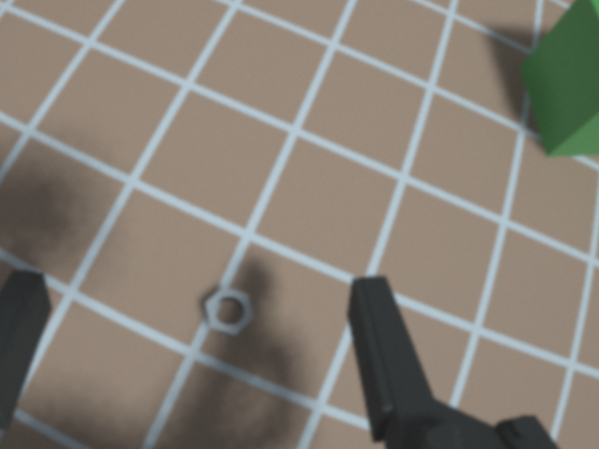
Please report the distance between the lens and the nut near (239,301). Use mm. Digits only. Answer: 170
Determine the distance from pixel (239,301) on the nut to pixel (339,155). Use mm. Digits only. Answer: 62
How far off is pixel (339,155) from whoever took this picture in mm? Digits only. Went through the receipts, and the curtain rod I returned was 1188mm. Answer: 197
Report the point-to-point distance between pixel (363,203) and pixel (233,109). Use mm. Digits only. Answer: 55
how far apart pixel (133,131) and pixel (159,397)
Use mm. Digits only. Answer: 88
